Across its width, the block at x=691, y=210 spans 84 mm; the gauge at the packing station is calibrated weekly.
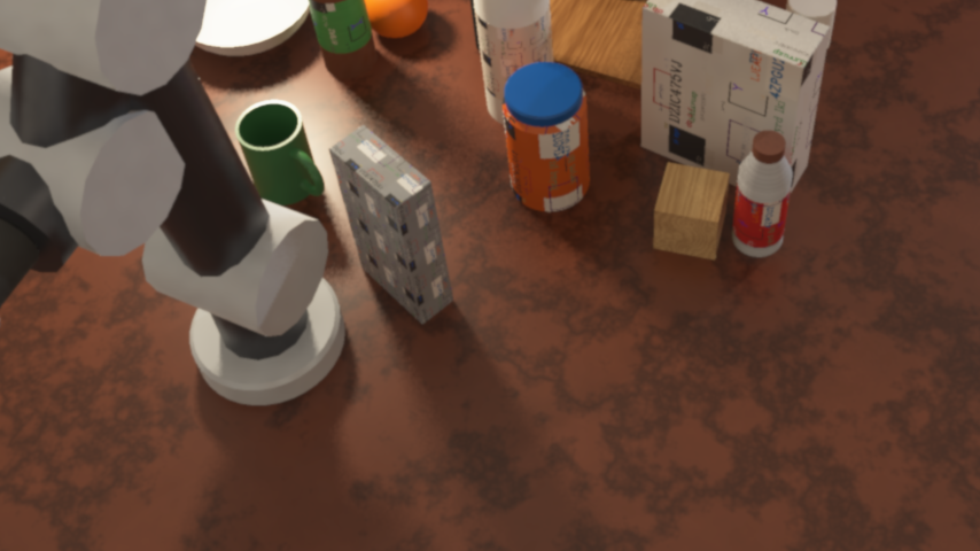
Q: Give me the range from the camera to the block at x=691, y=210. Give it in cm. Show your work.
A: True size ≈ 8.4 cm (given)
Edge pixels: (657, 204), (723, 216)
Apparent size = √((723 − 657)² + (216 − 204)²) = 67 px
Focal length ≈ 1270 px
Distance from the camera = focal length × true size ÷ apparent size = 1270 × 8.4 ÷ 67 = 159.2 cm
